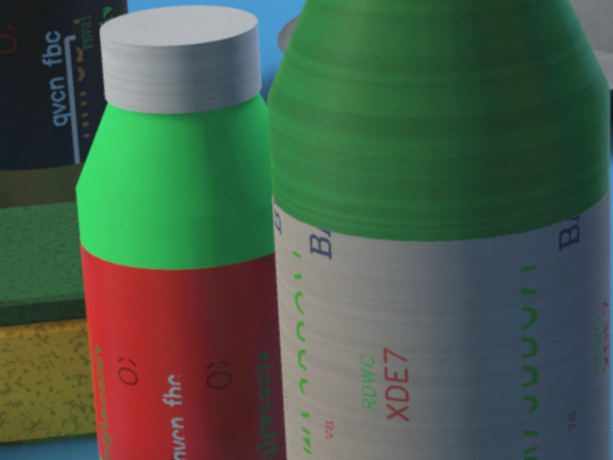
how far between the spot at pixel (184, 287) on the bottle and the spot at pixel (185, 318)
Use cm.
0.6
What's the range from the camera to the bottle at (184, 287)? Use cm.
42.2
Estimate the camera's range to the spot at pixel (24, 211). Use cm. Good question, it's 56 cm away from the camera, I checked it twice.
56
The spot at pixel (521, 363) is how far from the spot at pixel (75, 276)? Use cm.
18.1
